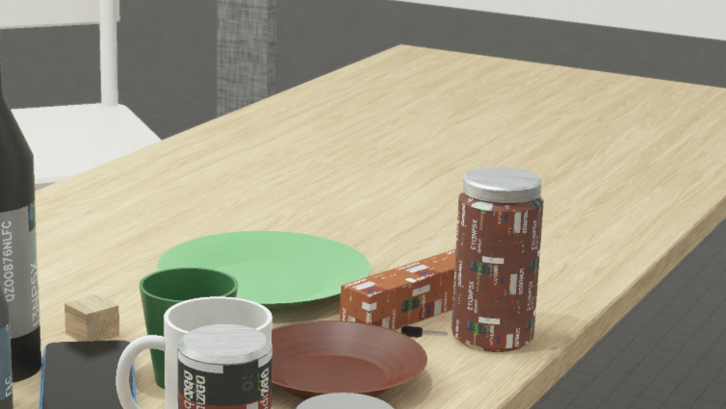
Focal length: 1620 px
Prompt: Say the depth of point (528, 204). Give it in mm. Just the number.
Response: 1400

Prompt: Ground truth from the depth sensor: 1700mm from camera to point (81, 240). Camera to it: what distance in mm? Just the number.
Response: 1700

